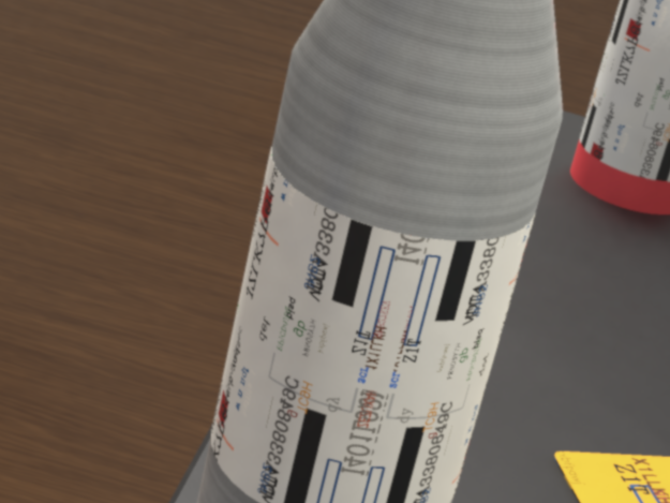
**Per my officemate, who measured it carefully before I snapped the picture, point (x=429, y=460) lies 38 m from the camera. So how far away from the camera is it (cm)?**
I think there's been a mix-up: it looks like 37.9 cm, not 38 m.

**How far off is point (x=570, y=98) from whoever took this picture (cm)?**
approx. 360.2 cm

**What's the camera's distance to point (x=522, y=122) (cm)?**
approx. 34.5 cm

